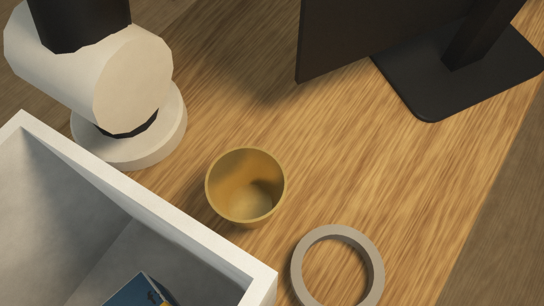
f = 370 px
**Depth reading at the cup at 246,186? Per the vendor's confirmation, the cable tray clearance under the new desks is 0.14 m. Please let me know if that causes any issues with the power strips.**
Somewhere near 0.454 m.

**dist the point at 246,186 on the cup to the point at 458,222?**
About 0.254 m.

